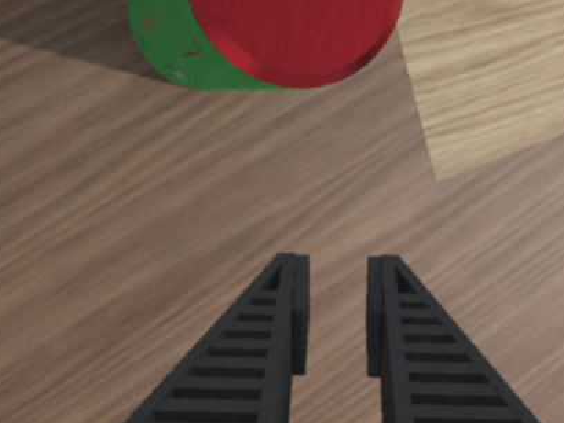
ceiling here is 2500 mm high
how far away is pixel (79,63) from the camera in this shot The distance from the camera to pixel (79,63) is 316 mm.
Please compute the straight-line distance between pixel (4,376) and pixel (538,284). Between pixel (4,376) and pixel (538,284), the distance is 255 mm.
